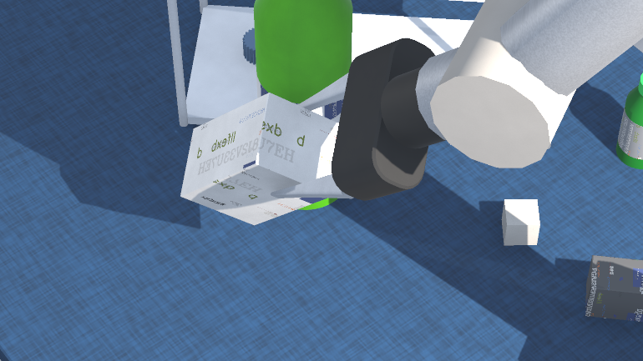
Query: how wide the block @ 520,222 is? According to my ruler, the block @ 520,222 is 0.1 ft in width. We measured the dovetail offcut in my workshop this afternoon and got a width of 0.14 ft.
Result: The stated value is 0.1 ft.
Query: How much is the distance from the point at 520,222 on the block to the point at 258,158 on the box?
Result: 0.9 ft
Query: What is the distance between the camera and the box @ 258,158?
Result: It's 3.9 ft away.
